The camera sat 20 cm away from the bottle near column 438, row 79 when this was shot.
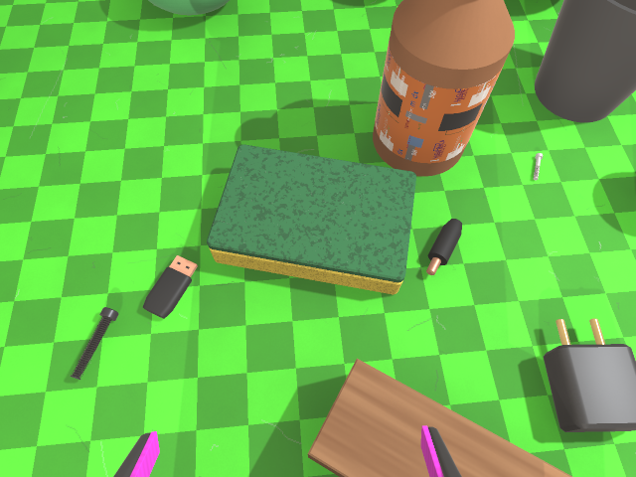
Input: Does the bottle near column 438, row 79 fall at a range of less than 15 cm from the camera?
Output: nope
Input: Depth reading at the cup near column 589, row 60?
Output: ~24 cm
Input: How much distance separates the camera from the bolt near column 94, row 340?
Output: ~21 cm
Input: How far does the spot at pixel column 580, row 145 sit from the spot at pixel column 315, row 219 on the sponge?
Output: ~17 cm
